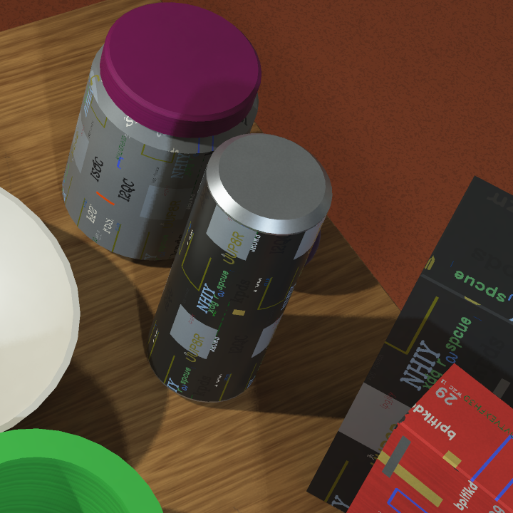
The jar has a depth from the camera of 79.7 cm.
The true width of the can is 5.1 cm.
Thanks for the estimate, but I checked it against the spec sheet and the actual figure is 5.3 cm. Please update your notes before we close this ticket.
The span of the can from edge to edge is 5.3 cm.
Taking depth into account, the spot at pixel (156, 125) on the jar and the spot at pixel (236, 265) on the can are 8.8 cm apart.
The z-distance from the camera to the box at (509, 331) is 70.7 cm.
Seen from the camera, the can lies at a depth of 77 cm.
